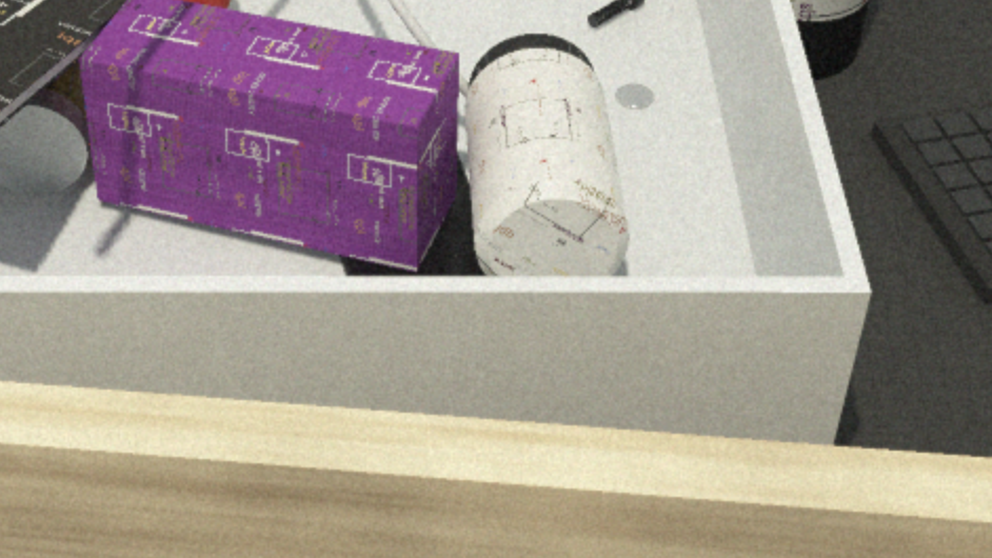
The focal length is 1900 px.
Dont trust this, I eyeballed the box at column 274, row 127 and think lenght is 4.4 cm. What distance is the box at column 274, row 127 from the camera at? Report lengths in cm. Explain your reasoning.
Real size ≈ 18.0 cm
Edges: (84, 95), (455, 165)
Size in pixels = √((455 - 84)² + (165 - 95)²) = 378 px
Distance = focal length · real size / size in pixels = 1900 · 18.0 / 378 = 90.5 cm
